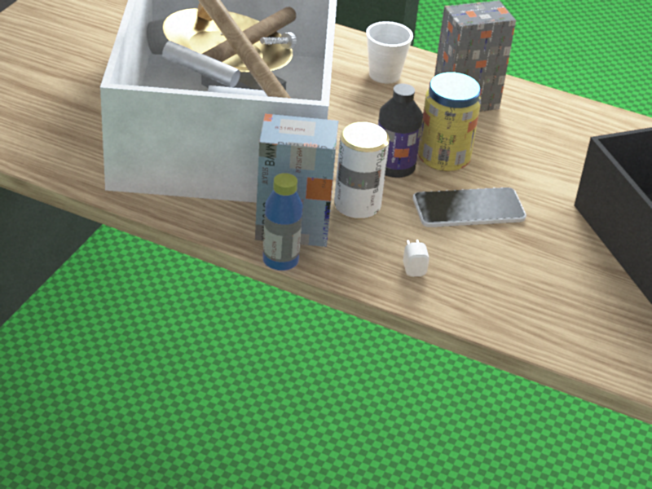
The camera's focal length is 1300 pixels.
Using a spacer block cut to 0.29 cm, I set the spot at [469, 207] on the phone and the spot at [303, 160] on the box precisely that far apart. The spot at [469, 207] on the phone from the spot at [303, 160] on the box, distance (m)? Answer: I think there's been a mix-up: it looks like 0.29m, not 0.29 cm.
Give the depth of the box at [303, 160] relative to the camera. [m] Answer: 1.66m
